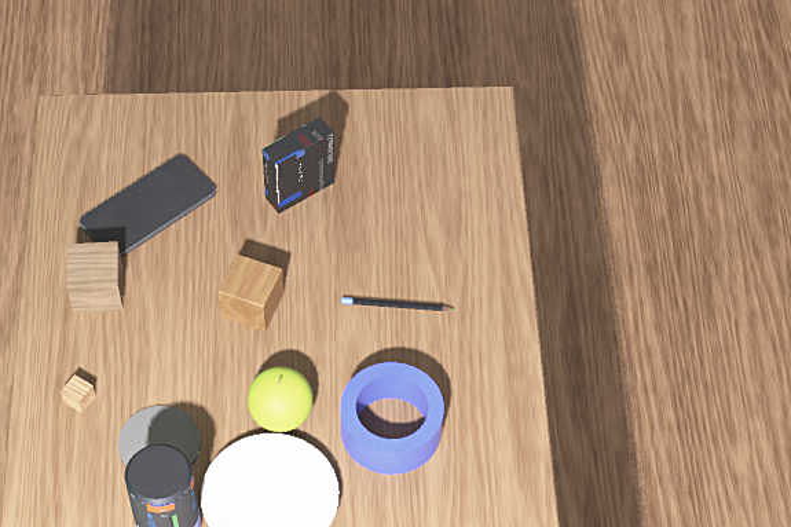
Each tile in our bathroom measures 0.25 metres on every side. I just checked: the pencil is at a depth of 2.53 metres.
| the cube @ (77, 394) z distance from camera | 2.42 metres. |
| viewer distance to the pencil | 2.53 metres. |
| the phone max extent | 0.21 metres. |
